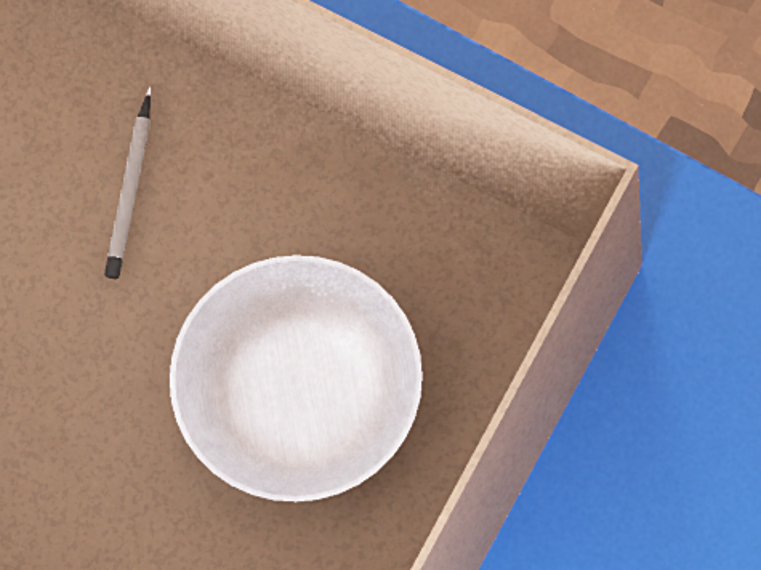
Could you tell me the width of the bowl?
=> Roughly 0.14 m.
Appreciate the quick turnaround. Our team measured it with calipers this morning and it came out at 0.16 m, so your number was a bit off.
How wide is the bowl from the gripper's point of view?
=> 0.16 m.
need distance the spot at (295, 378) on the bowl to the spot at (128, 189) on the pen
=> Roughly 0.17 m.
